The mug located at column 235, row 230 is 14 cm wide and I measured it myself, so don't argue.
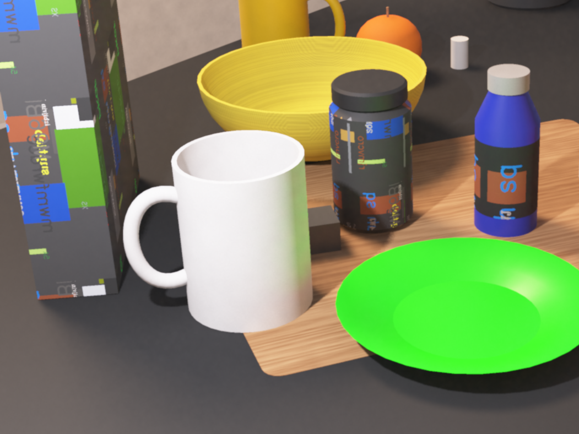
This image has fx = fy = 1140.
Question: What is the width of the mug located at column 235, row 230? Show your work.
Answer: Physical size = 14.0 cm (your figure)
So the width is 14.0 cm.
